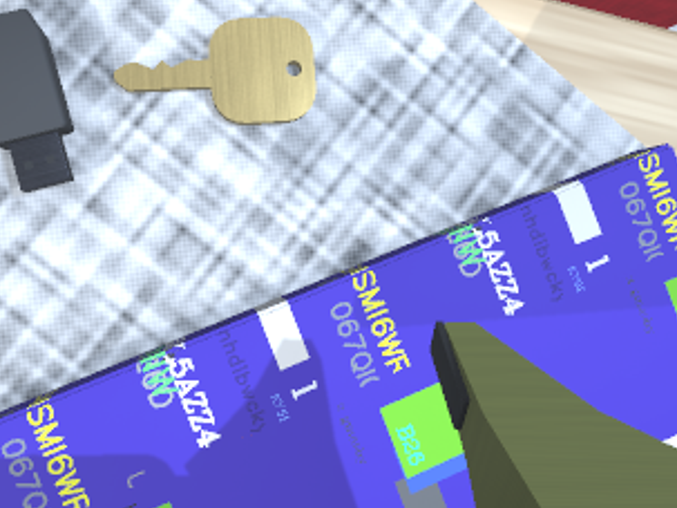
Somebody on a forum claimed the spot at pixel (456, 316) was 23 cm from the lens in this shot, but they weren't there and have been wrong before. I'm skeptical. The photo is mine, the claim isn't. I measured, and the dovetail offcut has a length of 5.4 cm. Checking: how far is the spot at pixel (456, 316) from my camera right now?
16.2 cm
